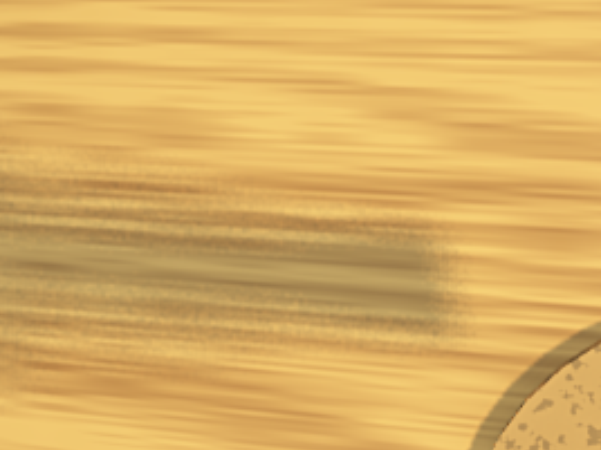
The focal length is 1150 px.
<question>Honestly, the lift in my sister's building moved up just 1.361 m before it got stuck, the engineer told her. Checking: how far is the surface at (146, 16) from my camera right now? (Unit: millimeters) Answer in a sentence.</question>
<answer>The surface at (146, 16) sits about 204 mm away.</answer>
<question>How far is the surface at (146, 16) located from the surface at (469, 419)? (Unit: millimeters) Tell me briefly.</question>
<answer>Somewhere around 90 mm.</answer>
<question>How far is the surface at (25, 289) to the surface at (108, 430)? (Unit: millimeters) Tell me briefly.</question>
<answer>About 31 mm, straight-line.</answer>
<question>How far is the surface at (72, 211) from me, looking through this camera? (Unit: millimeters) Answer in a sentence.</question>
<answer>The depth is 213 mm.</answer>
